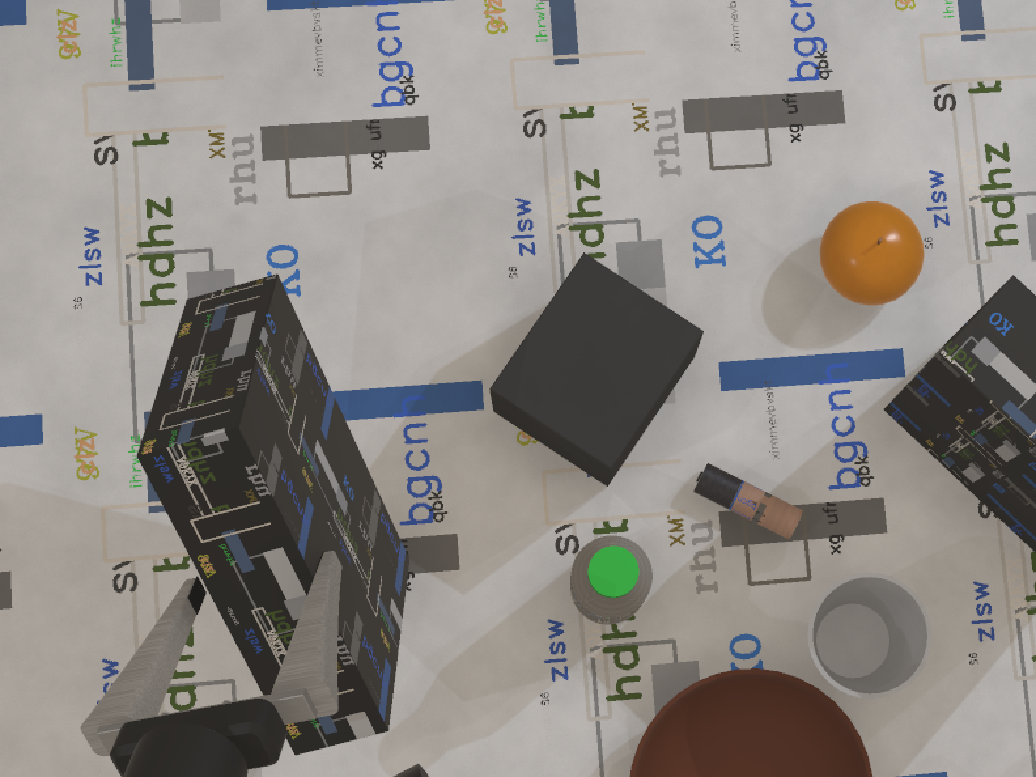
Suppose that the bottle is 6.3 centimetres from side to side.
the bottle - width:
6.3 centimetres
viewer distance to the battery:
183.2 centimetres
